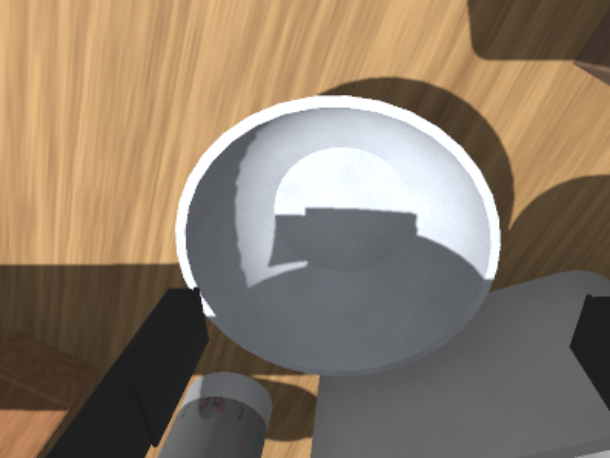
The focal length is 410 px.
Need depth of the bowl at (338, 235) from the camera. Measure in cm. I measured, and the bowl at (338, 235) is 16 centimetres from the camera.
16
